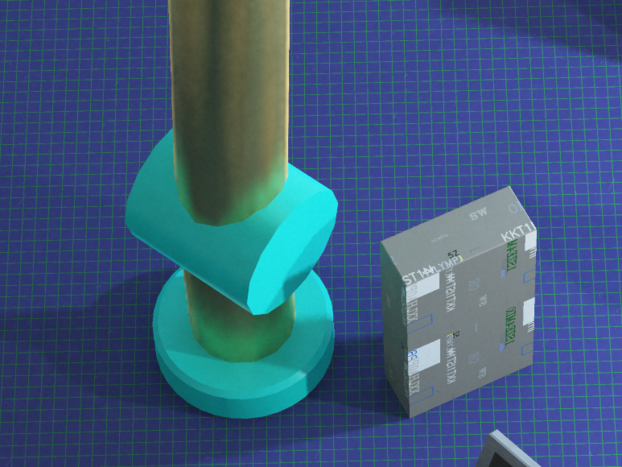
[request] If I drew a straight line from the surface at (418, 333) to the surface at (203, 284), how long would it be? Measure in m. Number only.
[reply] 0.15
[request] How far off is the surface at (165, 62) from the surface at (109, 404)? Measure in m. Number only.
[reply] 0.29
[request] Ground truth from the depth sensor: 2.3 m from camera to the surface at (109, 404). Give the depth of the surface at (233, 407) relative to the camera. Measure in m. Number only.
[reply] 2.27
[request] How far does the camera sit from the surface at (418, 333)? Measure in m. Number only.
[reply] 2.2
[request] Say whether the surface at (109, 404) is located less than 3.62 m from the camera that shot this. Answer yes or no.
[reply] yes
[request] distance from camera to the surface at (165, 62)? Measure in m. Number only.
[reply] 2.44
